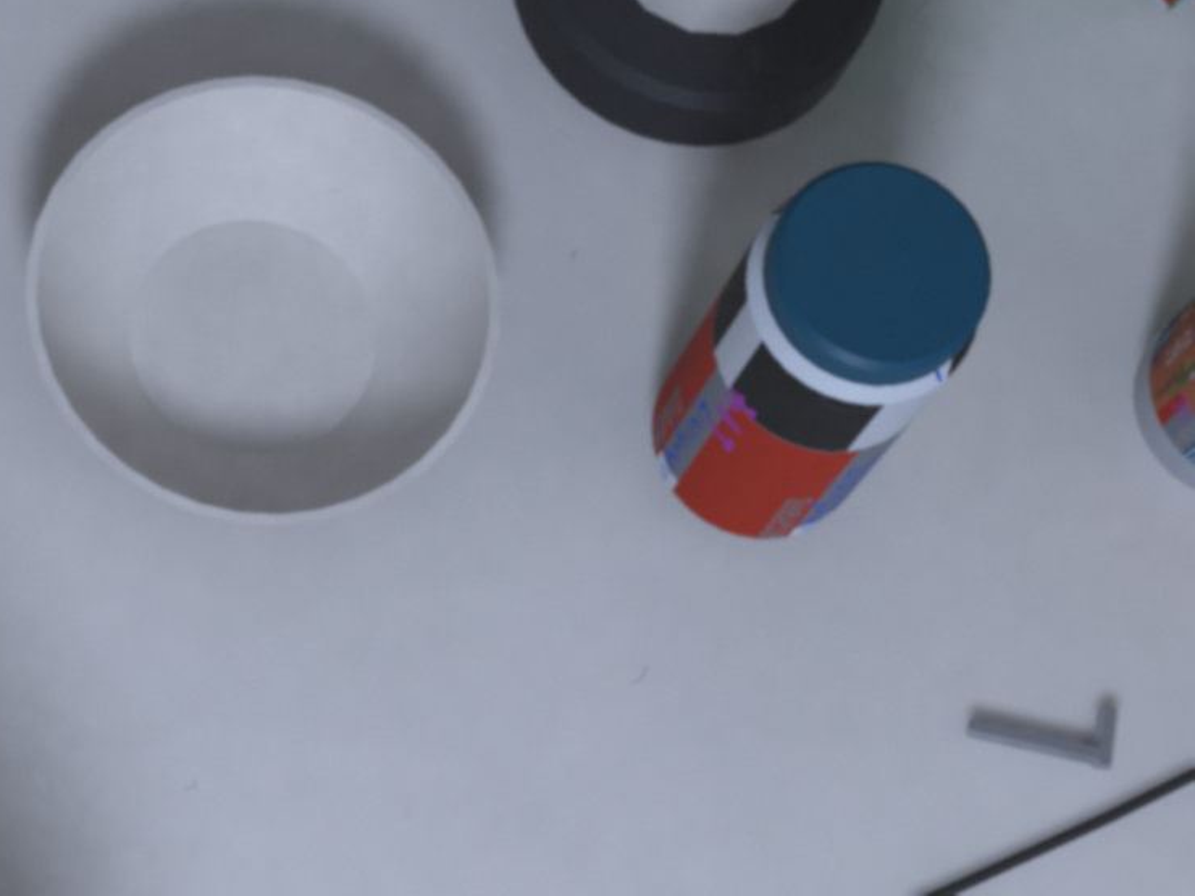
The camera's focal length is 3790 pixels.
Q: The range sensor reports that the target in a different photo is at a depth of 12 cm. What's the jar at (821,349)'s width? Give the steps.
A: Distance from the camera ≈ 98.6 cm
Edge pixels: (727, 281), (911, 419)
Span in pixels = √((911 - 727)² + (419 - 281)²) = 230 px
Real span = distance from the camera · span in pixels / focal length = 98.6 · 230 / 3790 = 6.0 cm
